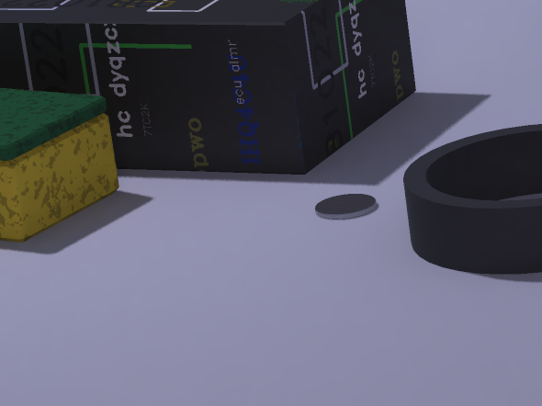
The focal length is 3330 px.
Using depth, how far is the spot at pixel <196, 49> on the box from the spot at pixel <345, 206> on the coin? approximately 9.6 cm
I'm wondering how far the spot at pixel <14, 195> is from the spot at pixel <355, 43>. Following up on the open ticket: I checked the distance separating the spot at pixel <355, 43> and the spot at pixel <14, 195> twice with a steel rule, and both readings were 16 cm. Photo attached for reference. 16 cm
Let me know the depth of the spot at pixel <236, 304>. approximately 115.4 cm
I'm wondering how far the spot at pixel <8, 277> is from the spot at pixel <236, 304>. approximately 10.2 cm
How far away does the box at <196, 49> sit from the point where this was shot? approximately 128.3 cm
